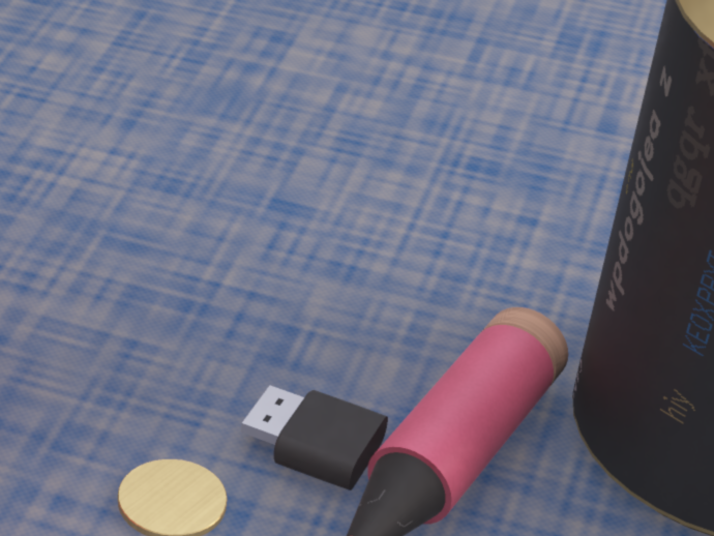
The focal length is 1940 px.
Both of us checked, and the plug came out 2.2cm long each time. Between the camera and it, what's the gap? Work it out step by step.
Real size = 2.2 cm (your figure)
Edges: (251, 409), (372, 455)
Size in pixels = √((372 - 251)² + (455 - 409)²) = 129 px
Depth = focal length × real size / size in pixels = 1940 × 2.2 / 129 = 33.1 cm
